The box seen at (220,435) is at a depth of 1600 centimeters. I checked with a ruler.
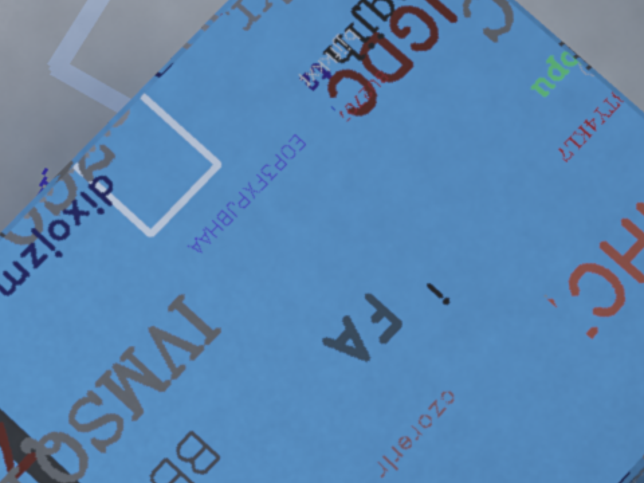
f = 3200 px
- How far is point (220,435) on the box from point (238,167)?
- Approx. 2.9 centimeters
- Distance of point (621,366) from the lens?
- Approx. 33.7 centimeters
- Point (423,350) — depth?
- Approx. 33.7 centimeters
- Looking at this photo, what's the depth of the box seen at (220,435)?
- 1600 centimeters can't be right. It looks like about 33.4 centimeters.
